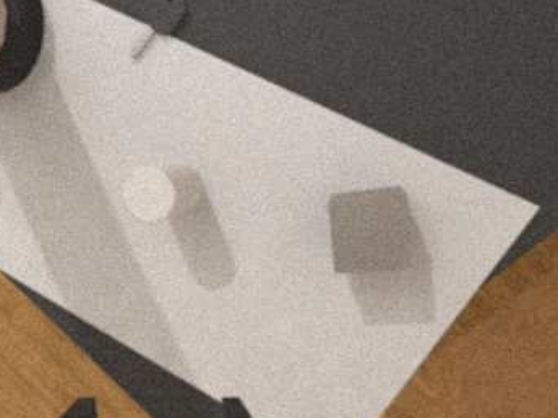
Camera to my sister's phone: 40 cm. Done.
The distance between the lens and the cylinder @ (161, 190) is 23.7 cm.
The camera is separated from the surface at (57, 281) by 30.9 cm.
